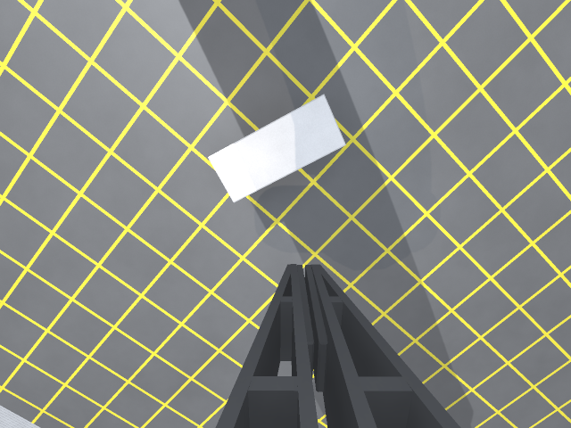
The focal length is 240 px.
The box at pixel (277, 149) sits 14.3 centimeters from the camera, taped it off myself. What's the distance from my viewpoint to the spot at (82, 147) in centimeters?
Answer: 18.8 centimeters
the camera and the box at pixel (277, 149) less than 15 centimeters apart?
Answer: Yes
